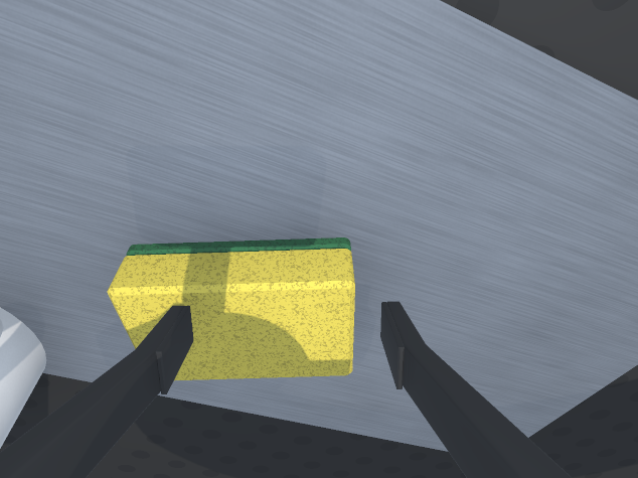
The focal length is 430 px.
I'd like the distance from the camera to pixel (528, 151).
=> 15.3 centimetres.
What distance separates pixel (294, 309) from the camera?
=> 16.3 centimetres.
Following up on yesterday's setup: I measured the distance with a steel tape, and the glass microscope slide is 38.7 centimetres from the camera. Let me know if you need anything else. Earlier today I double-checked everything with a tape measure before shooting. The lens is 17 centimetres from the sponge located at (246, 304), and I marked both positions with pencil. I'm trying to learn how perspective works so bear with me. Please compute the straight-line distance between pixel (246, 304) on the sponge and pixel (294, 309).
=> 1.9 centimetres.
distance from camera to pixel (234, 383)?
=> 25.8 centimetres.
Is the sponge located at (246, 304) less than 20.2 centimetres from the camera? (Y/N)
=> Y.
